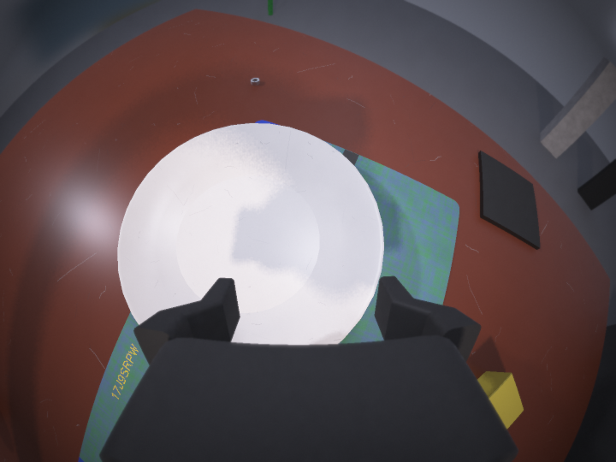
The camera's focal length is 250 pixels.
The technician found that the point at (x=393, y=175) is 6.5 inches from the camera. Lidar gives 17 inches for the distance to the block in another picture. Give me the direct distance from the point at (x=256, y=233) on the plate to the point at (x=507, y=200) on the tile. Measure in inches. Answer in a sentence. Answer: I get 7.9 inches.
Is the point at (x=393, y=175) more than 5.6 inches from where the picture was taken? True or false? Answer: true
